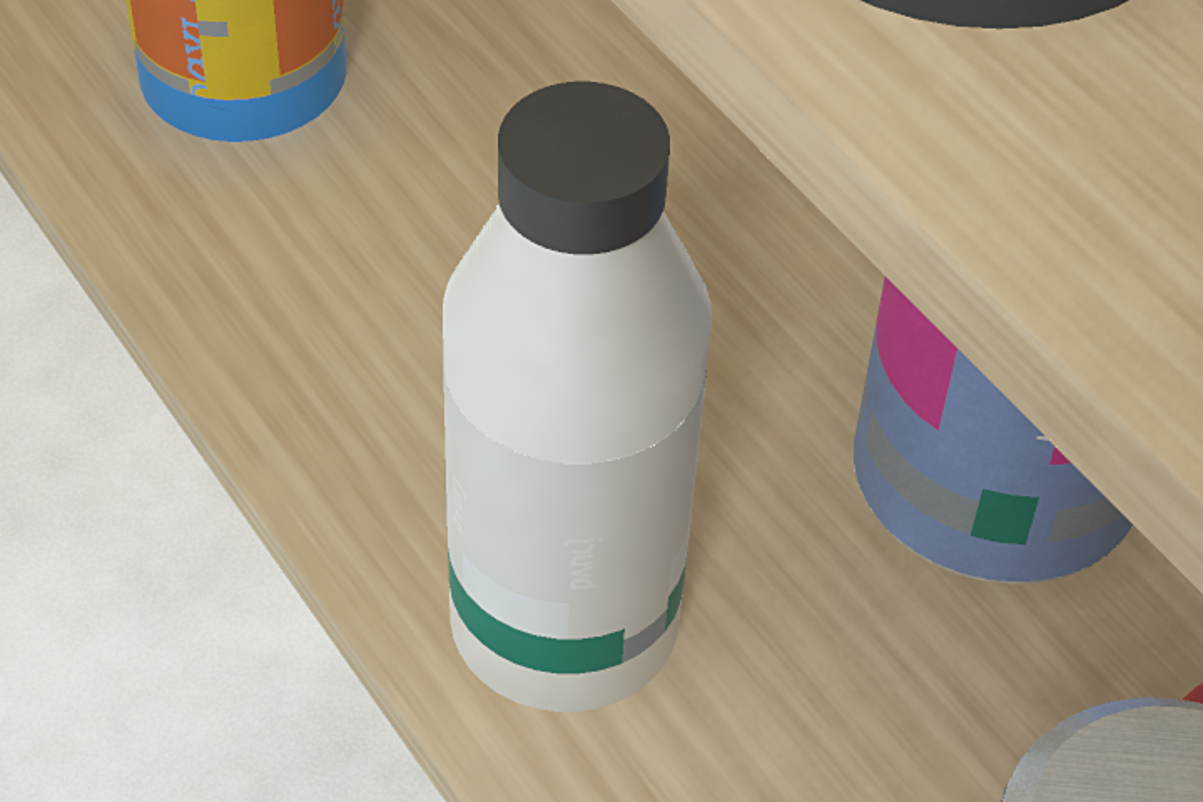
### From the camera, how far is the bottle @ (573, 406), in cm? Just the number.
43.3

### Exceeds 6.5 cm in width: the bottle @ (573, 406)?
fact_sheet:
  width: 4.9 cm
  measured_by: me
No

